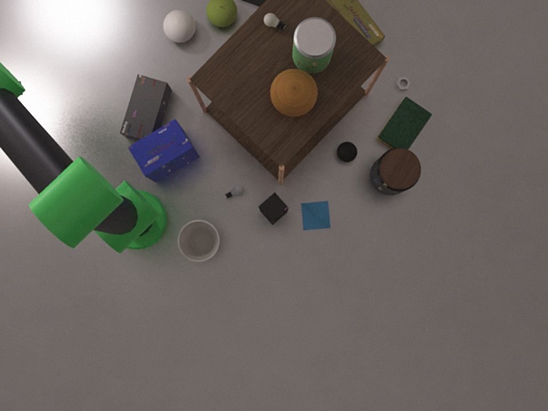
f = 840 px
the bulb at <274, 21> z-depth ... 142 cm.
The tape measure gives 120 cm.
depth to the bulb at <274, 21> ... 120 cm.
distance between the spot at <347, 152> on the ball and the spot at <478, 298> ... 35 cm.
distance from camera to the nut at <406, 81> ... 148 cm.
